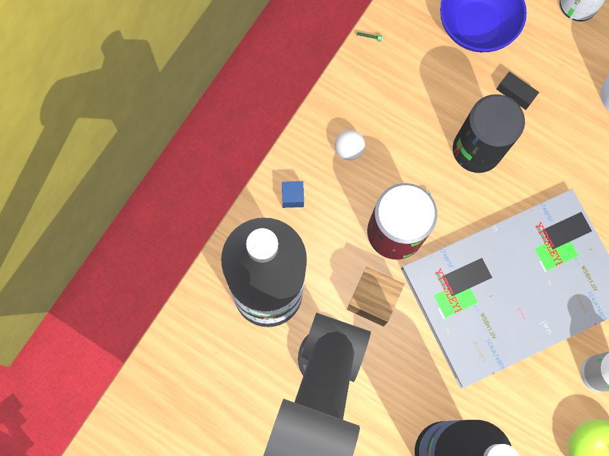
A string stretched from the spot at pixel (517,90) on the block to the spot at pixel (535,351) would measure 34.3 cm.
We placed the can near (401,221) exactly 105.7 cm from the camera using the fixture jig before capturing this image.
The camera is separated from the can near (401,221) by 105.7 cm.
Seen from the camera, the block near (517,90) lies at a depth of 119 cm.
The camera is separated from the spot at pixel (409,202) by 106.2 cm.
